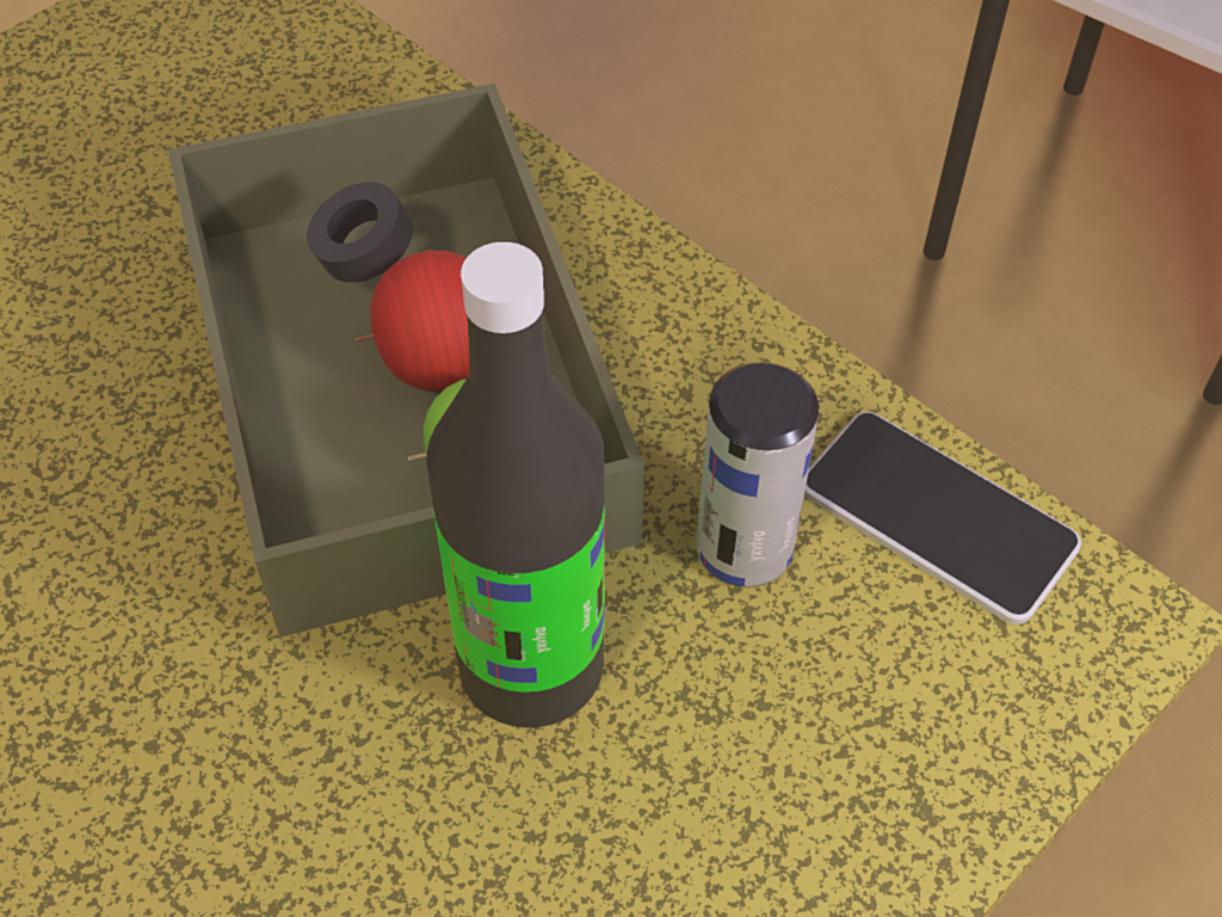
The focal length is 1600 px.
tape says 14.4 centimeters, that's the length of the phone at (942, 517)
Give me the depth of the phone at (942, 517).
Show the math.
Real span ≈ 14.4 cm (your figure)
Edges: (830, 445), (1054, 584)
Span in pixels = √((1054 − 830)² + (584 − 445)²) = 264 px
Depth = focal length × real span ÷ span in pixels = 1600 × 14.4 ÷ 264 = 87.3 cm
